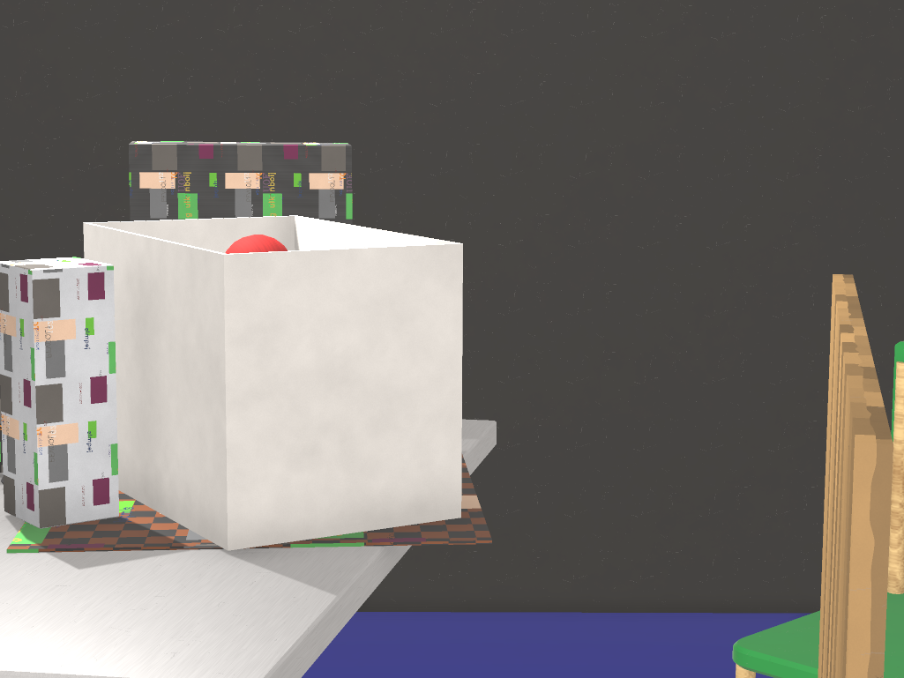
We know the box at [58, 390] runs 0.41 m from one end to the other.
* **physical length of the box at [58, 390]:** 0.41 m
